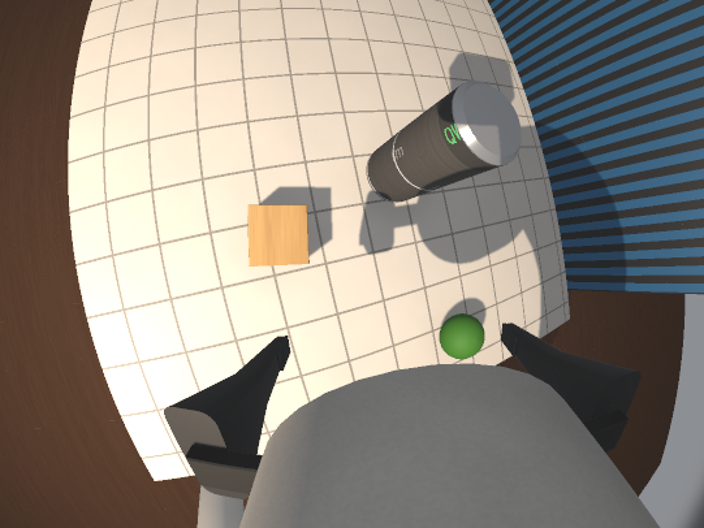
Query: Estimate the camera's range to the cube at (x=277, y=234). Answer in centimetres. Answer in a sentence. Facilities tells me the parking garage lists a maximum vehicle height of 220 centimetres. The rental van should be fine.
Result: In camera coordinates, the cube at (x=277, y=234) has a depth of 20.8 centimetres.
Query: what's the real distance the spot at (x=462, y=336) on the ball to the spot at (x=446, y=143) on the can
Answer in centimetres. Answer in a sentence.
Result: The 3D distance between the spot at (x=462, y=336) on the ball and the spot at (x=446, y=143) on the can comes to 16.7 centimetres.
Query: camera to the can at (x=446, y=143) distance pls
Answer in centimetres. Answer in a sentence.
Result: Seen from the camera, the can at (x=446, y=143) lies at a depth of 16.2 centimetres.
